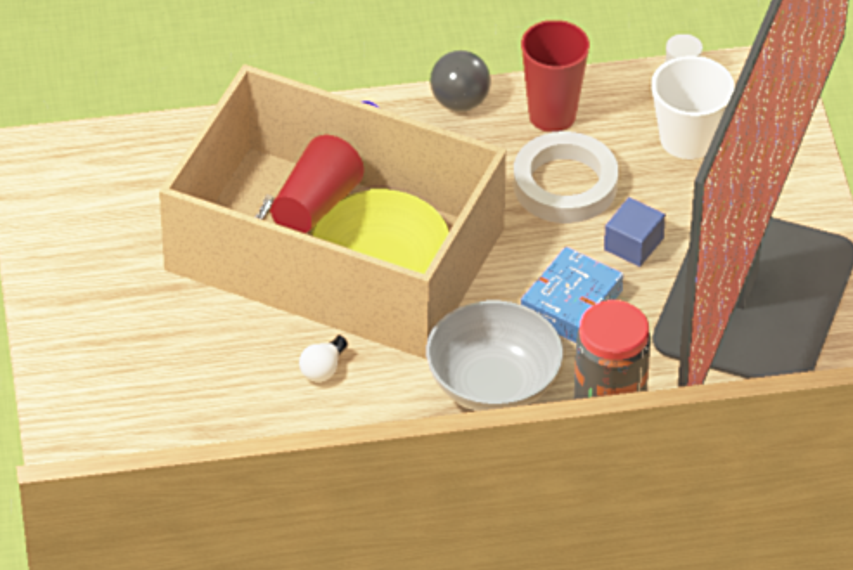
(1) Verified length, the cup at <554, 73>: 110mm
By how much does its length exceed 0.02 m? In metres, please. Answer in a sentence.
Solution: It works out to 0.09 m.
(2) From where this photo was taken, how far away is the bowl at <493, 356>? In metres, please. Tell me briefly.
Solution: Depth: 3.83 m.
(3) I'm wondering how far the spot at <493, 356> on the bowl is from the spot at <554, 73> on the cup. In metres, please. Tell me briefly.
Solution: Straight line: 0.31 m.
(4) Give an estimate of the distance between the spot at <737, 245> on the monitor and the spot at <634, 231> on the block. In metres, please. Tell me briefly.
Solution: 0.24 m
